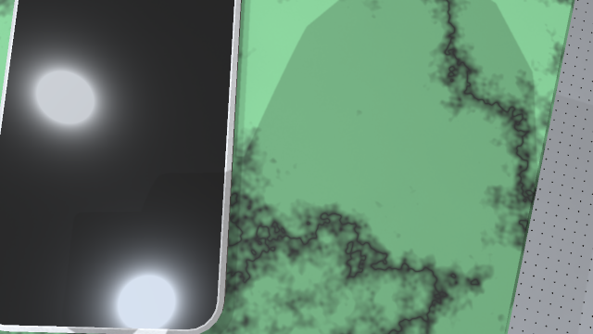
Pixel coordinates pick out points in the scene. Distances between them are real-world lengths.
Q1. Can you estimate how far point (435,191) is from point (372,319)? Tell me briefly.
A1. ~4.7 cm

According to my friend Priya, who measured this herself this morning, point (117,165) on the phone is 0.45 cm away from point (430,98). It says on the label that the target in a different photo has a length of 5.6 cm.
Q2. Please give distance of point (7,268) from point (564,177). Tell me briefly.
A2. 105.9 cm

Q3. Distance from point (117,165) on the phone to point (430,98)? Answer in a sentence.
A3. About 10.7 cm, going by the photo. Is 0.45 cm a typo?

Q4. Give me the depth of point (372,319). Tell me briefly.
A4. Estimated at 16.8 cm.

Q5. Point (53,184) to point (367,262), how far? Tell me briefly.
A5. About 10.2 cm.

